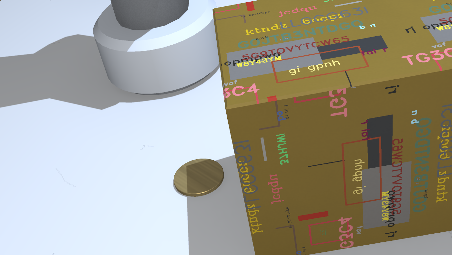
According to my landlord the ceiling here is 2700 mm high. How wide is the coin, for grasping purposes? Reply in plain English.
I'd estimate 23 mm.
